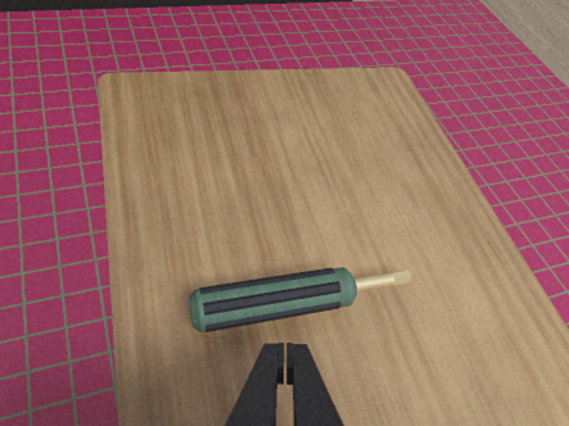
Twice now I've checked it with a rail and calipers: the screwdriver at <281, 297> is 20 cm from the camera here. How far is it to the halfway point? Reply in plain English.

That comes to 10 cm.

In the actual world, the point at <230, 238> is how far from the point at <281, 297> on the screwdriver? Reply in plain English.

Measured in 3D, the distance from the point at <281, 297> on the screwdriver to the point at <230, 238> is 5.5 cm.

